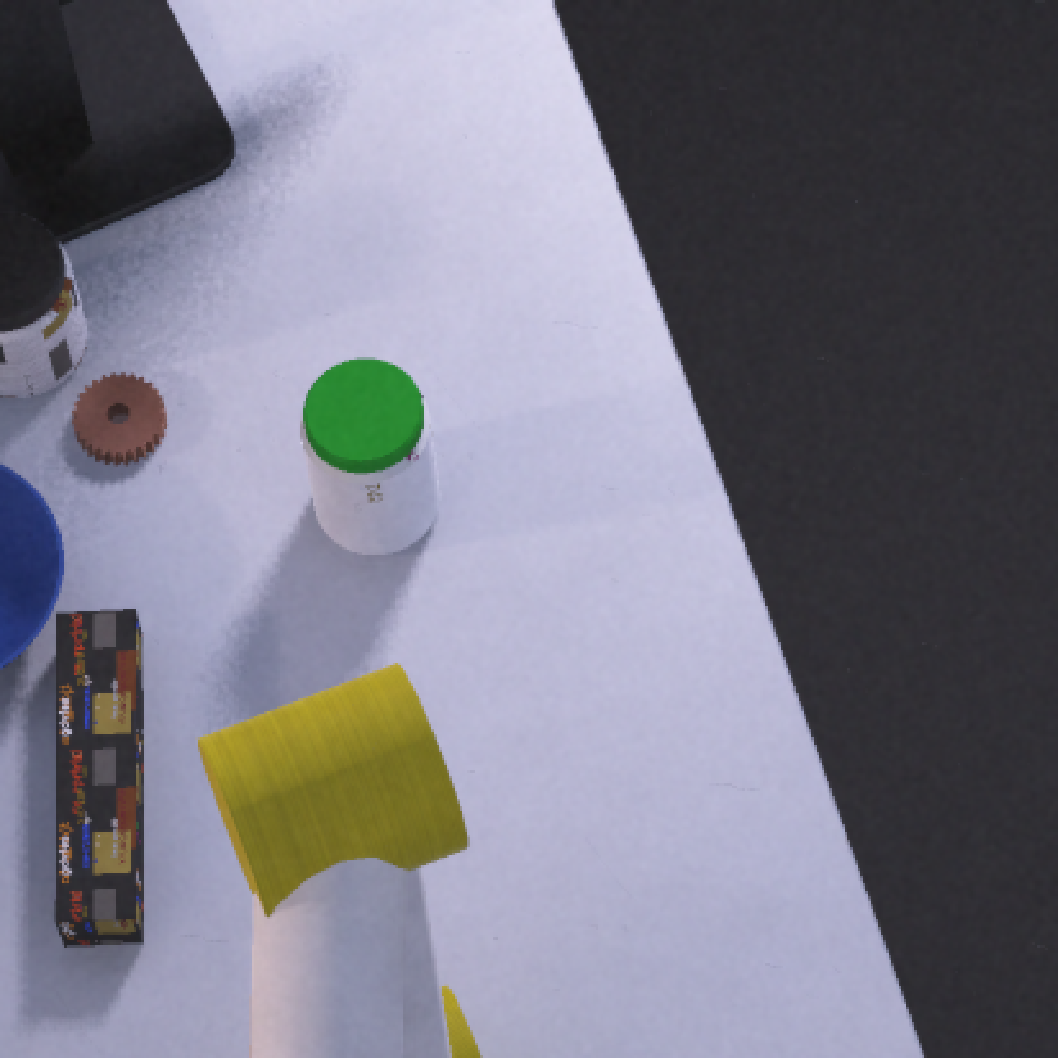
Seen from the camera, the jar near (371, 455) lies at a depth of 2.8 m.
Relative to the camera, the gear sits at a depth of 2.96 m.
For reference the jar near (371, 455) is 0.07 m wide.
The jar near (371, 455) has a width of 0.07 m.
